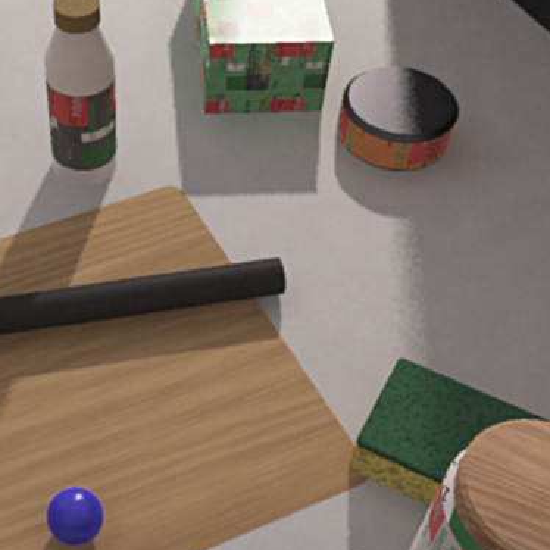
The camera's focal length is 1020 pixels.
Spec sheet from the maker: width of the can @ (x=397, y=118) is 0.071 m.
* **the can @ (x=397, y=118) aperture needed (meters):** 0.071
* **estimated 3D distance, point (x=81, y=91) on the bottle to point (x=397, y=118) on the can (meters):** 0.205
